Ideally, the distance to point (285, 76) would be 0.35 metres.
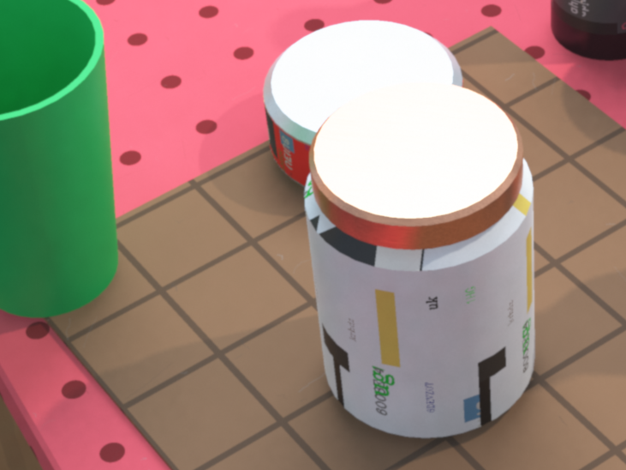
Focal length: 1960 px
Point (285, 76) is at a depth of 0.835 metres.
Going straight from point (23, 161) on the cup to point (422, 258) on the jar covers 0.16 metres.
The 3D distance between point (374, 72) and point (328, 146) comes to 0.156 metres.
